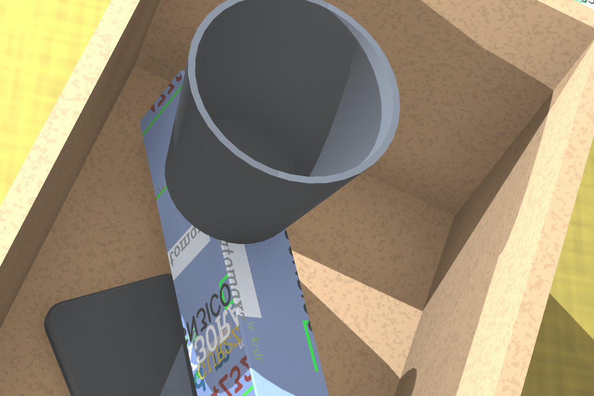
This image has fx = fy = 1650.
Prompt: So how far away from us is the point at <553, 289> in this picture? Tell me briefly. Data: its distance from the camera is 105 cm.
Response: Depth: 105 cm.

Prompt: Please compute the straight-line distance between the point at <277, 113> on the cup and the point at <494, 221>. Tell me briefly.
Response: 13.6 cm

